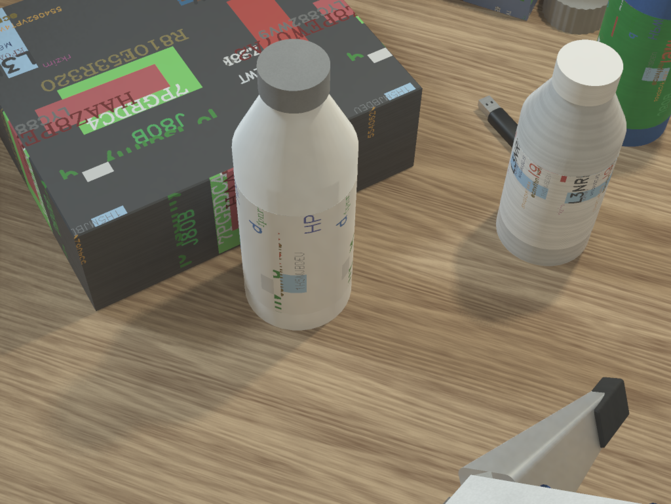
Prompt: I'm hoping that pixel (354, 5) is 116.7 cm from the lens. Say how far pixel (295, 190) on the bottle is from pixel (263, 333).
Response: approximately 11.3 cm

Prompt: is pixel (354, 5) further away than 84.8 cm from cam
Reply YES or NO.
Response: NO

